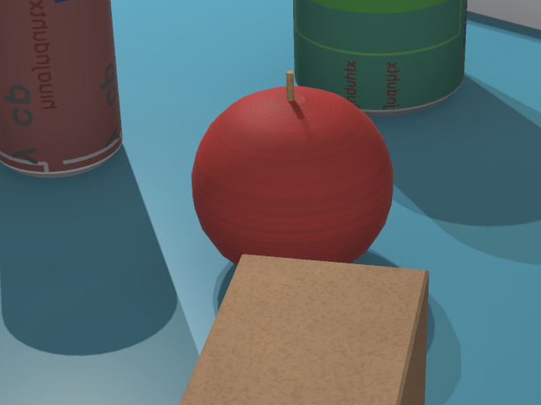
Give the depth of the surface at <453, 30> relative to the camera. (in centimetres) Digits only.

63.1

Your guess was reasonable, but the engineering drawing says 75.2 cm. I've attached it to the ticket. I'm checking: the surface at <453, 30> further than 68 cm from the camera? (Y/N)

Y

